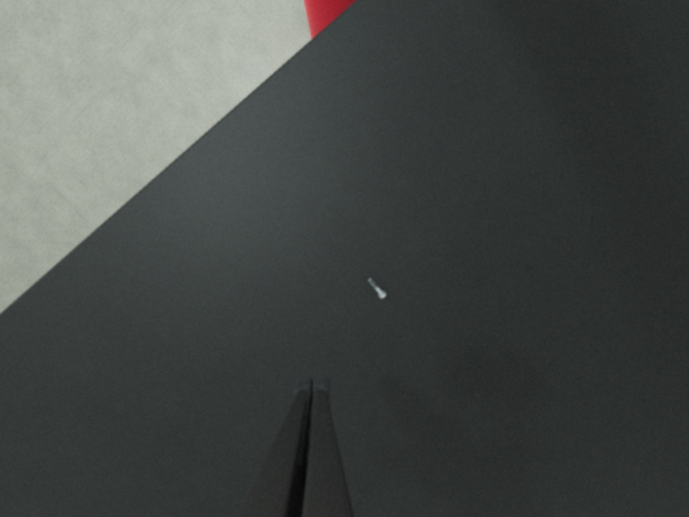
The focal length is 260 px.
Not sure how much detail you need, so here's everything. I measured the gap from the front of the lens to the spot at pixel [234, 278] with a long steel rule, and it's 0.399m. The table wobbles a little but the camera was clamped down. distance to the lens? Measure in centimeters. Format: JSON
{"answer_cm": 39.9}
